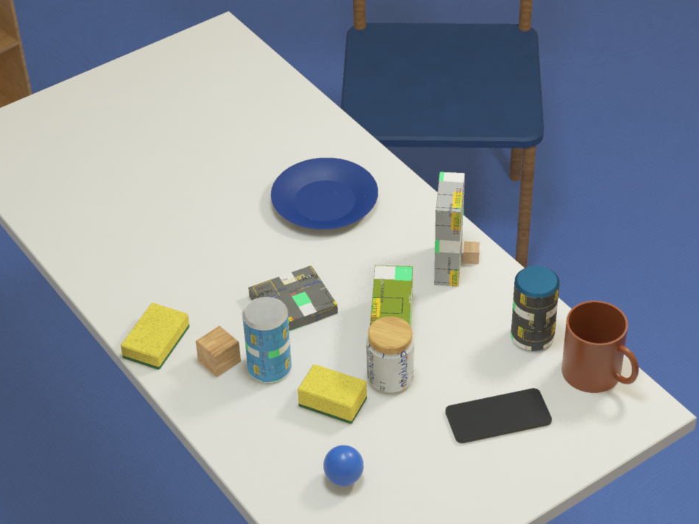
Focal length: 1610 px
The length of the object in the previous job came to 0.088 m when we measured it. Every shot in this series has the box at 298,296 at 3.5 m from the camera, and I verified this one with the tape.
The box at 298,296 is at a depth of 3.5 m.
